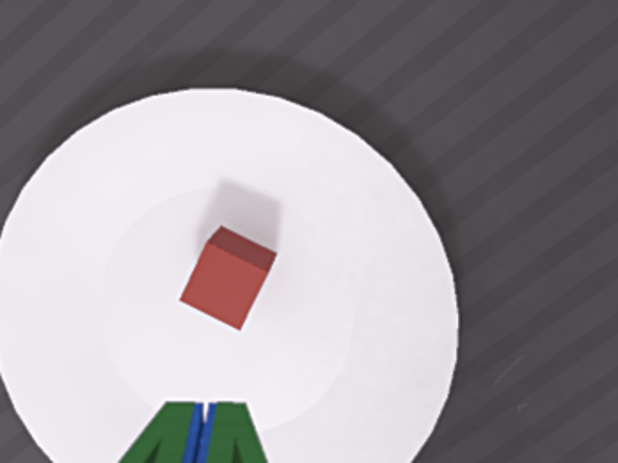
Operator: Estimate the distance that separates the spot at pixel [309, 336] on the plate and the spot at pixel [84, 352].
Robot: Around 11.5cm
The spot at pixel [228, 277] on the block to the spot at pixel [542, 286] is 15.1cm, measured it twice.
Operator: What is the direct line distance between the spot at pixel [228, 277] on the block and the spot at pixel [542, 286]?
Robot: 15.1cm
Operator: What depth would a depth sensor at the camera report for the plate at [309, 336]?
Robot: Around 32.4cm
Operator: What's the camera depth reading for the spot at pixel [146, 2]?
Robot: Around 29.5cm
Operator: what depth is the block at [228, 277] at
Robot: Around 28.7cm
